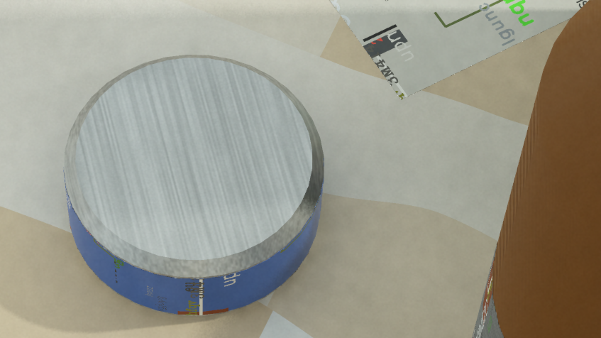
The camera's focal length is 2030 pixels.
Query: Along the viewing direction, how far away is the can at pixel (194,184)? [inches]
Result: It's roughly 25.7 inches from the lens.
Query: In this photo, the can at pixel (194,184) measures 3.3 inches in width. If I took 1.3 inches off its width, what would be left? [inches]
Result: It works out to 2 inches.
